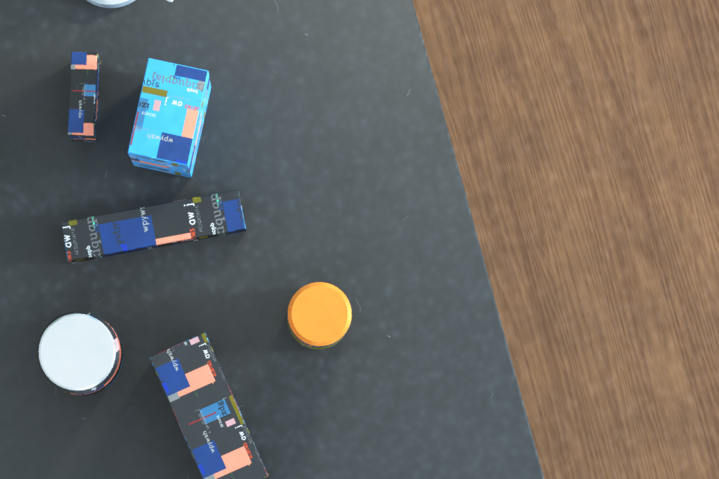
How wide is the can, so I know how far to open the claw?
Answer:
Approx. 0.2 feet
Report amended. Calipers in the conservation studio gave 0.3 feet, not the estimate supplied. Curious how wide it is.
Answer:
0.3 feet
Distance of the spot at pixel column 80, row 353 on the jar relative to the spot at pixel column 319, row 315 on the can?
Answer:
Approx. 1.1 feet
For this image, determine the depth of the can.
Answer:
Approx. 15.6 feet
